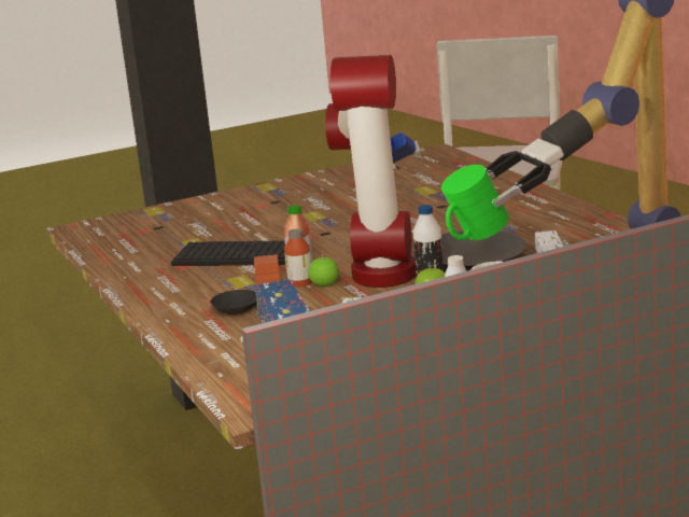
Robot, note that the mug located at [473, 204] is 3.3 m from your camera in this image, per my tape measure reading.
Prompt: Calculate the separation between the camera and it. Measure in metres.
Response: 3.3 m

